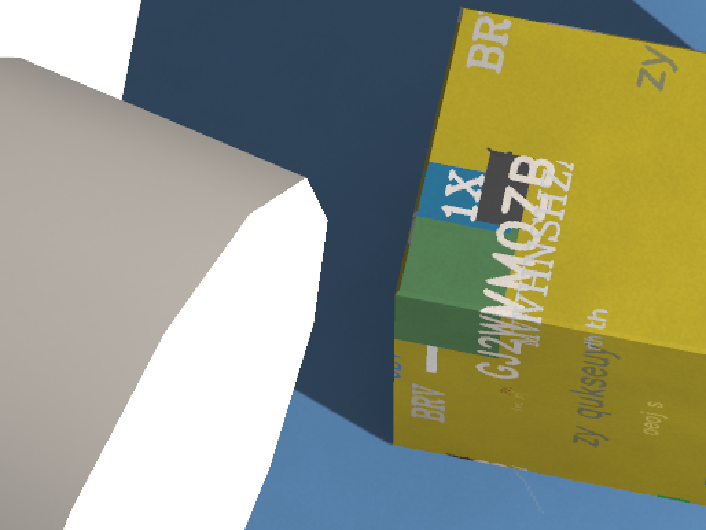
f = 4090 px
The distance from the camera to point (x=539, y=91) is 82.9 cm.
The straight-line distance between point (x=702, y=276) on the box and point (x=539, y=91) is 5.2 cm.
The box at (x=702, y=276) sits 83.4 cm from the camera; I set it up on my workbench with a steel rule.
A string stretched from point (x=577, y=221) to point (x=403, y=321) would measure 4.2 cm.
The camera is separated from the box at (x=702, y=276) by 83.4 cm.
